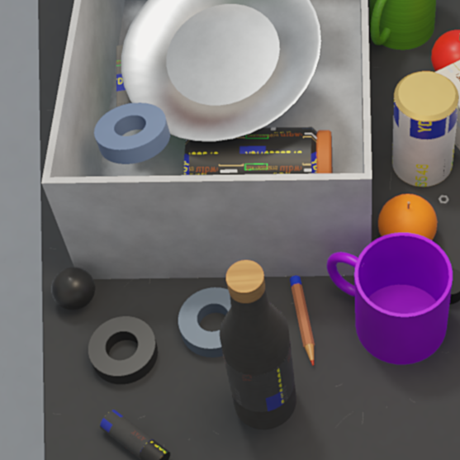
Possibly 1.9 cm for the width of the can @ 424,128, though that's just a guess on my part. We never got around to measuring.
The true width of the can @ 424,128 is 6.4 cm.
